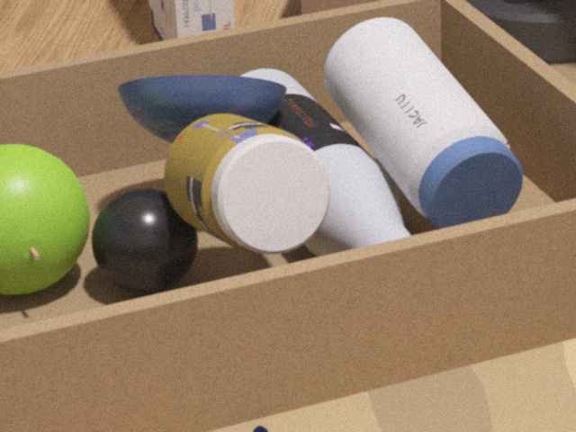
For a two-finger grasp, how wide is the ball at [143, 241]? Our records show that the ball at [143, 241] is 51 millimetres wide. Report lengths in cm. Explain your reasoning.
Real span ≈ 5.1 cm (given)
Answer: 5.1 cm
